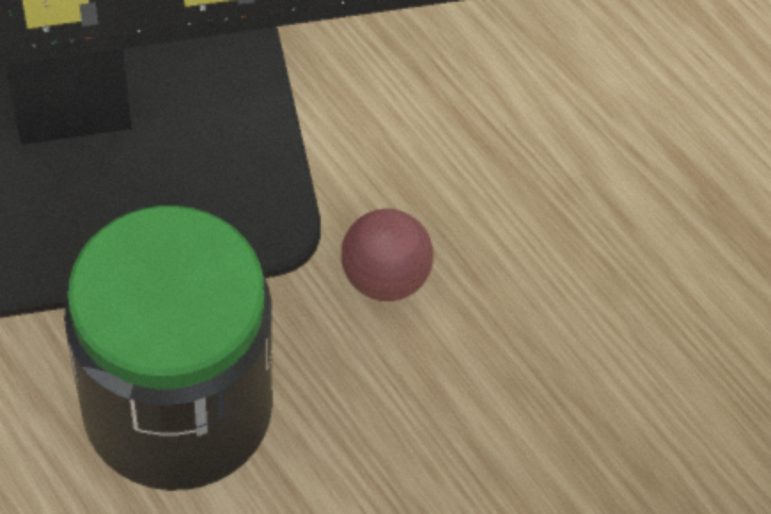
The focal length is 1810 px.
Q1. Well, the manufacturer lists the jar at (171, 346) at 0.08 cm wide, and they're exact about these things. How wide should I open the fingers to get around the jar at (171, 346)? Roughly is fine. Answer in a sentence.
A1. That 0.08 cm doesn't fit this picture. I'd estimate 0.08 meters.

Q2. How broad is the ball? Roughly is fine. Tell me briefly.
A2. roughly 0.04 meters

